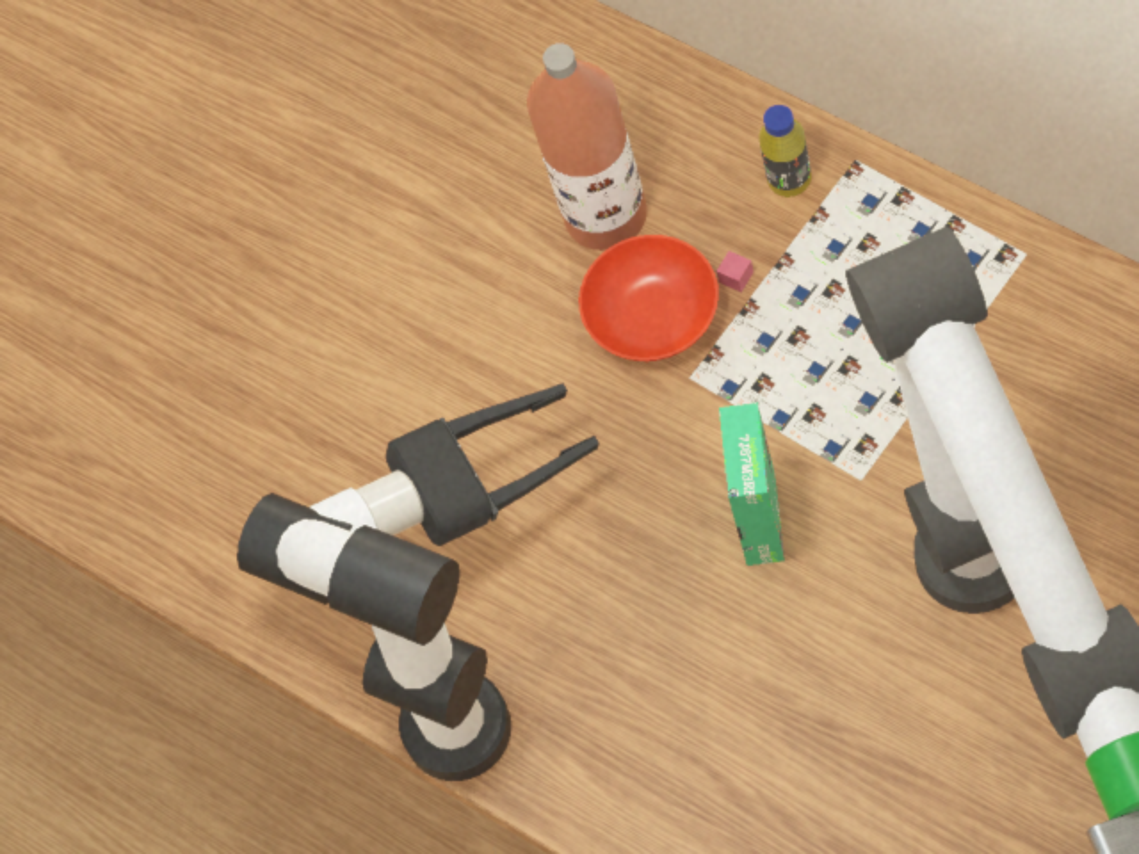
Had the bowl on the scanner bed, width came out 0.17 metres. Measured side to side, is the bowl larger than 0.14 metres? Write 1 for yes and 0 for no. 1
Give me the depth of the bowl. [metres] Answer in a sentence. That's 3.87 metres.
